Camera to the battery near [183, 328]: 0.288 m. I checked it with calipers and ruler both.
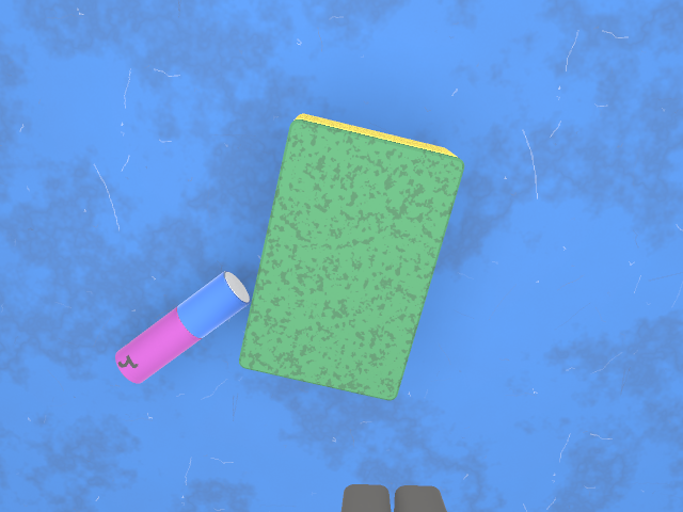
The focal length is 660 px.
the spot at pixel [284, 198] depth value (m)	0.252
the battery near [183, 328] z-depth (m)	0.288
